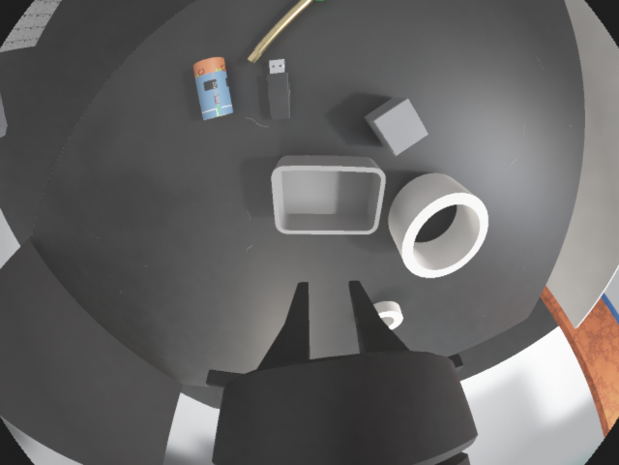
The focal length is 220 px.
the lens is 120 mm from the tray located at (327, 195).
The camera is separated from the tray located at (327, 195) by 120 mm.
